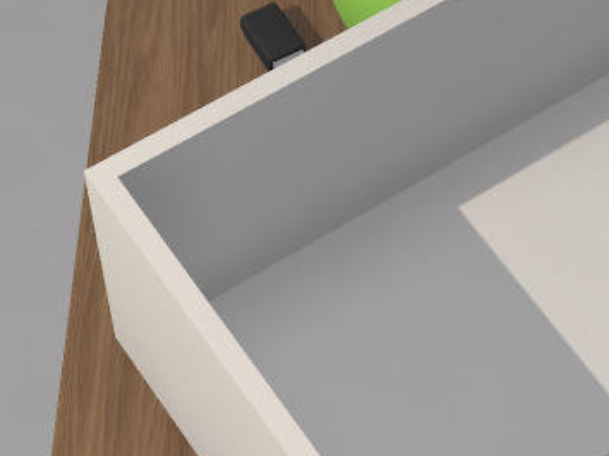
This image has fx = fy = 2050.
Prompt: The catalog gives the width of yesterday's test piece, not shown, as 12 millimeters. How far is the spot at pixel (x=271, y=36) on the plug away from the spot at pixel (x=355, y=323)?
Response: Around 135 millimeters, point to point.

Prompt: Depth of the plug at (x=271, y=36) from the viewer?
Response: Looks like 853 millimeters.

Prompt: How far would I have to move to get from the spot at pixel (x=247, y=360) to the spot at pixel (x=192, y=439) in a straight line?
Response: Straight line: 115 millimeters.

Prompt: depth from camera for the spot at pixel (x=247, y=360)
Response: Roughly 653 millimeters.

